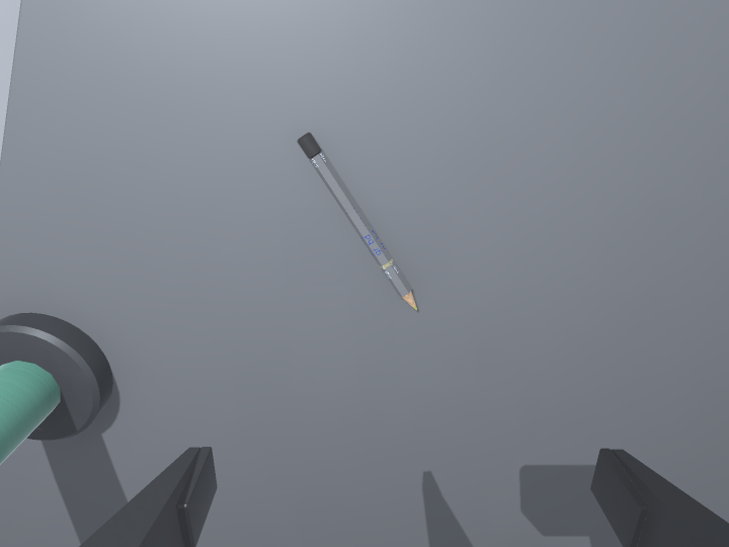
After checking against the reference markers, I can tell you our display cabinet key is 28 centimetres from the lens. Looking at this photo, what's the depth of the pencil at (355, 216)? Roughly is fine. 27 centimetres
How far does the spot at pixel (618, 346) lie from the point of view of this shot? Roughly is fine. 31 centimetres
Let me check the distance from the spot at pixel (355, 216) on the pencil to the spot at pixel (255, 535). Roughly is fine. 28 centimetres
